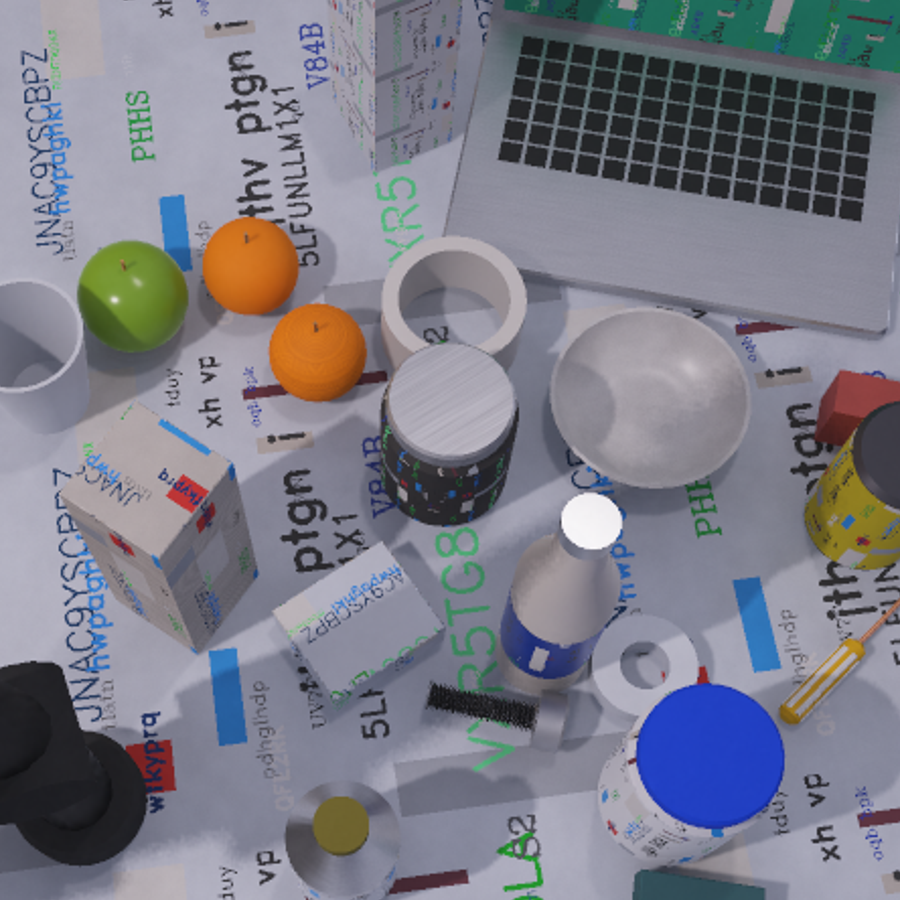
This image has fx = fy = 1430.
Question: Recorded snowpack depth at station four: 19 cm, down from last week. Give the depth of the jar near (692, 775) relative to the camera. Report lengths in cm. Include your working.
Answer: True size: about 7.8 cm
Opposite edges: (636, 722), (742, 828)
Size in pixels = sqrt((742 - 636)^2 + (828 - 722)^2) = 150 px
Distance from the camera = focal length * true size / size in pixels = 1430 * 7.8 / 150 = 74.4 cm
